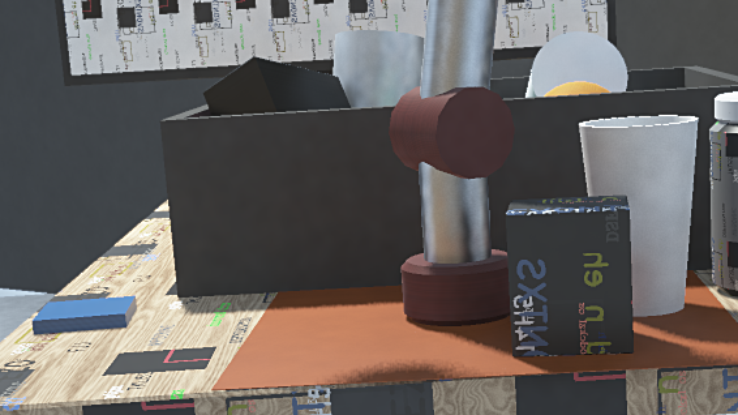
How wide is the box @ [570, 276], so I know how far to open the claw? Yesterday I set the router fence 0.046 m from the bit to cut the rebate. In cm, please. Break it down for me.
Depth ≈ 70.3 cm
Edges: (508, 279), (631, 273)
Size in the image = √((631 - 508)² + (279 - 273)²) = 123 px
Focal length ≈ 1370 px
True size = depth · size in the image / focal length = 70.3 · 123 / 1370 = 6.3 cm
